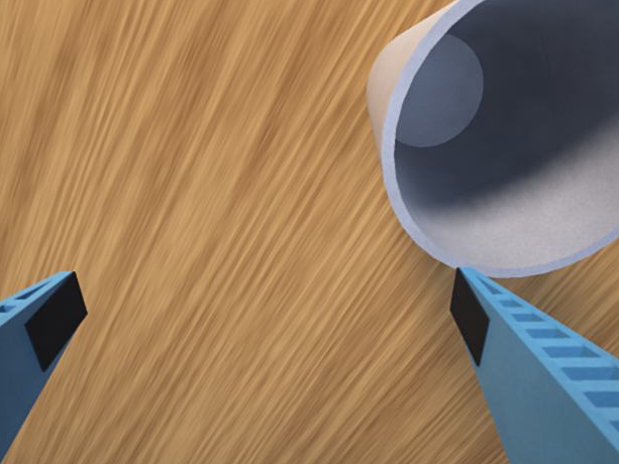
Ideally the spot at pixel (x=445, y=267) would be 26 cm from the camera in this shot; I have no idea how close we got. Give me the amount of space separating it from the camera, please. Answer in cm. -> 22.5 cm
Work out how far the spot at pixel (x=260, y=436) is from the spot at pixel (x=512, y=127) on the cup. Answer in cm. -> 22.8 cm
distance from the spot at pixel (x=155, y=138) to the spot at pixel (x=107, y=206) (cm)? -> 4.2 cm
